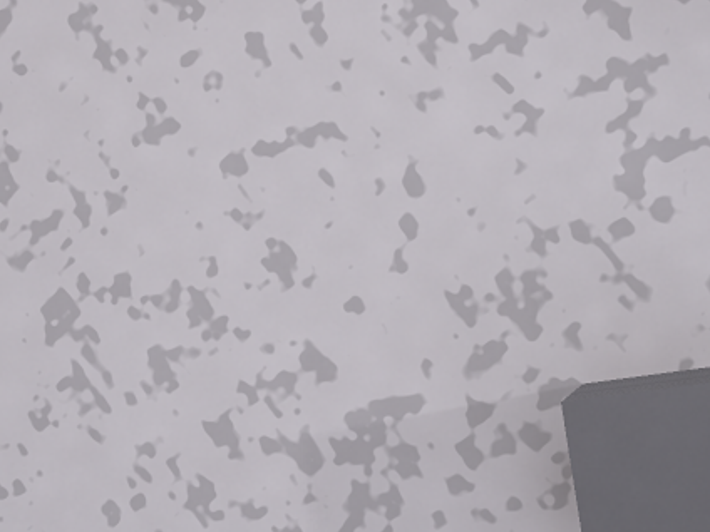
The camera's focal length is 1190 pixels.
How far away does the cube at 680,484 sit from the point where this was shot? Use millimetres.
Close to 222 millimetres.
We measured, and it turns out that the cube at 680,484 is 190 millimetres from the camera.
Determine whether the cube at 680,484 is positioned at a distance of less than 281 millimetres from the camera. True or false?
True.
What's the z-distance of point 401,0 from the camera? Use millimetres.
The depth is 238 millimetres.
